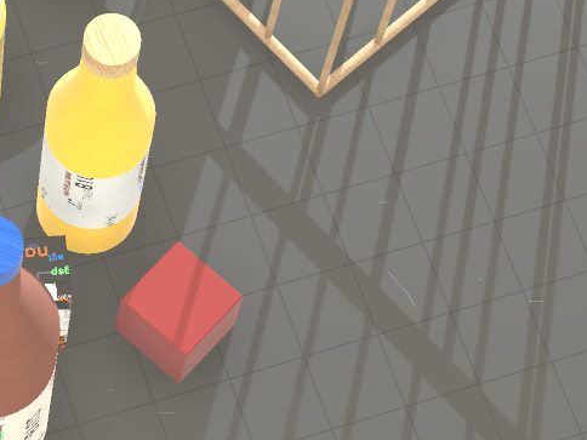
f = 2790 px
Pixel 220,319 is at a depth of 1.59 meters.
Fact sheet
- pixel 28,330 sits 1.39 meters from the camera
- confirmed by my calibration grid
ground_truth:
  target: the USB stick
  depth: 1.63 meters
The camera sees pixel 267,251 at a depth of 1.66 meters.
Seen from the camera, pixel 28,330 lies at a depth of 1.39 meters.
